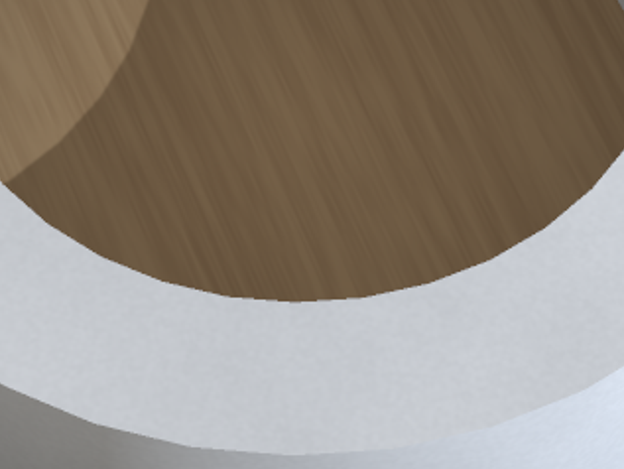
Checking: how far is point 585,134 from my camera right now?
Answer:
45.1 cm.
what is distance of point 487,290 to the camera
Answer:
41.2 cm.
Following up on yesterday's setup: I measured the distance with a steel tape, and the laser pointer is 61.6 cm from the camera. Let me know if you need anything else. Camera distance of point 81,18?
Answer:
46 cm.
